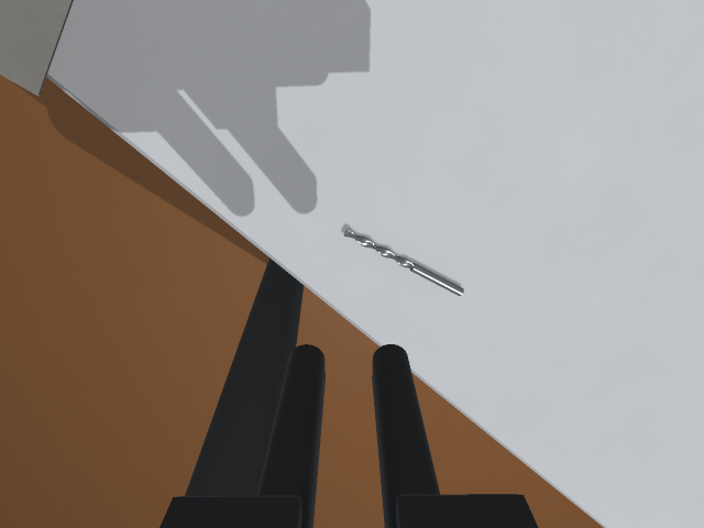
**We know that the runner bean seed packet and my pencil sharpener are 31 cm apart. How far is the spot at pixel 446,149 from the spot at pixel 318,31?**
~5.6 cm

